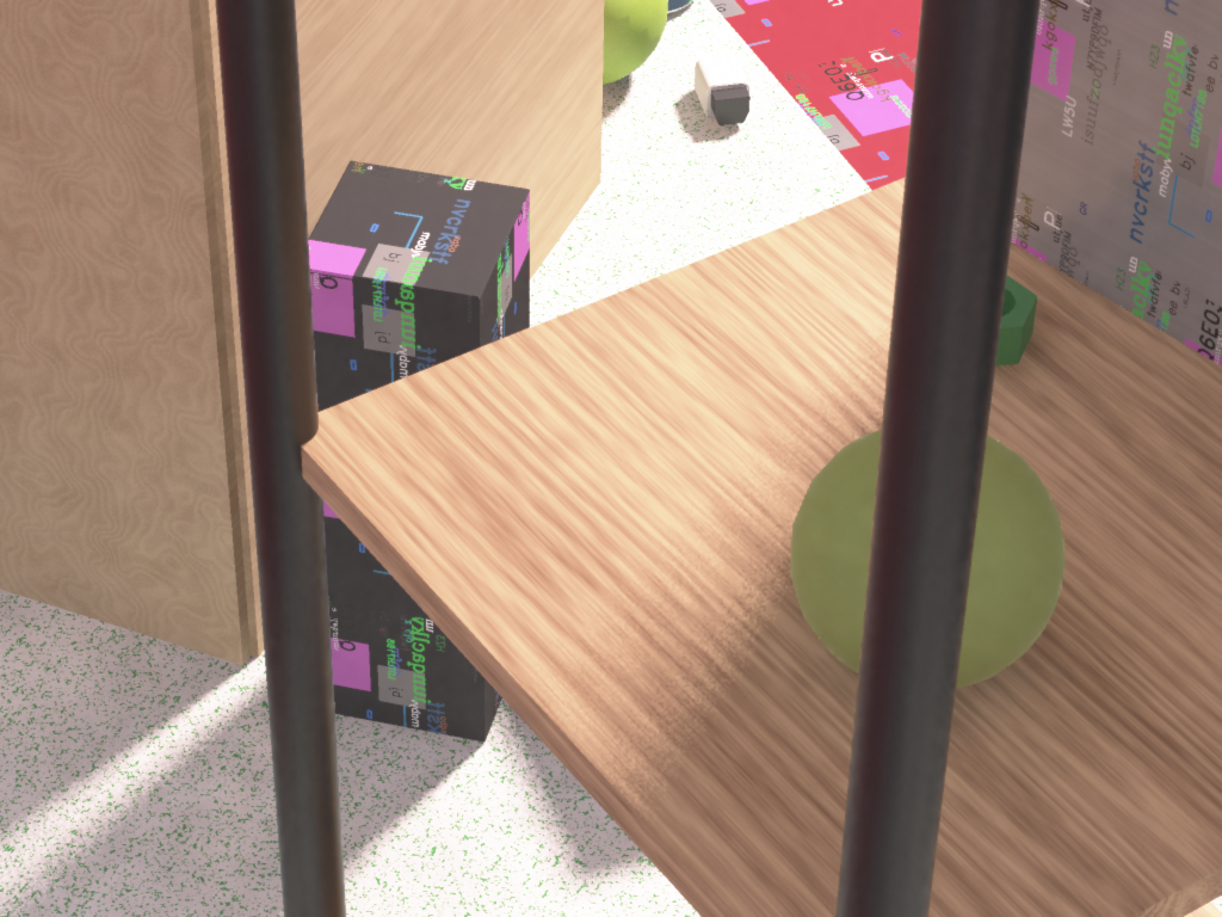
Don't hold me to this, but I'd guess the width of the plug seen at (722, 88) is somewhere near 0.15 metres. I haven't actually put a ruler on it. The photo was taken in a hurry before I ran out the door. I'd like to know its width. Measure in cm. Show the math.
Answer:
Distance from the camera ≈ 152.3 cm
Endpoints: (697, 93), (748, 87)
Size in the image = √((748 − 697)² + (93 − 87)²) = 51 px
Focal length ≈ 3190 px
Physical size = distance from the camera × size in the image / focal length = 152.3 × 51 / 3190 = 2.4 cm
